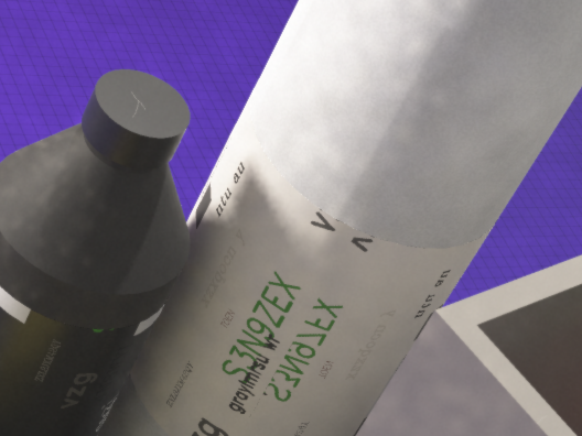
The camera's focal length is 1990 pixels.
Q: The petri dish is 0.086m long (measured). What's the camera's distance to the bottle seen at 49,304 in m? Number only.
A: 0.606
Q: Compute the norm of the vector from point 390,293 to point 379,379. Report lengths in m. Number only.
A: 0.047
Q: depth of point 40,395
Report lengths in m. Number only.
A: 0.631
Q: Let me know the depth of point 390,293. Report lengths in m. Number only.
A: 0.618
